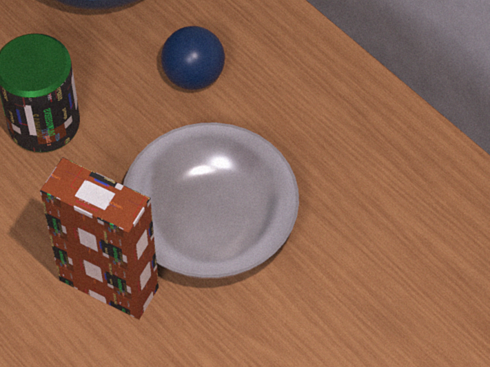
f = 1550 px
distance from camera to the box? 1.35 m.
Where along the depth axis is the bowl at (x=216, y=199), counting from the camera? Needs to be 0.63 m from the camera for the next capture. 1.52 m.
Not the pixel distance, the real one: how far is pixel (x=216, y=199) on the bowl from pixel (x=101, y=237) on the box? 0.2 m.
